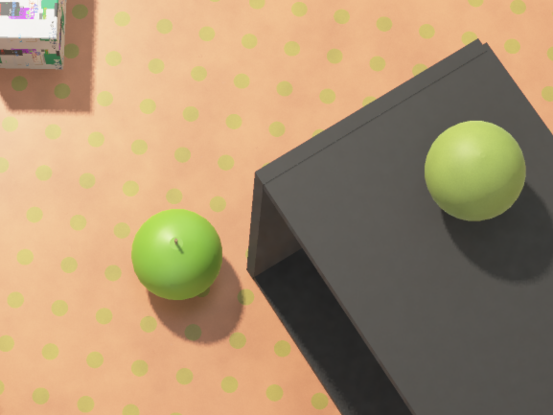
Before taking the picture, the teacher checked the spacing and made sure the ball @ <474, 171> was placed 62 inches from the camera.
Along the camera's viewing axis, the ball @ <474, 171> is 62 inches out.
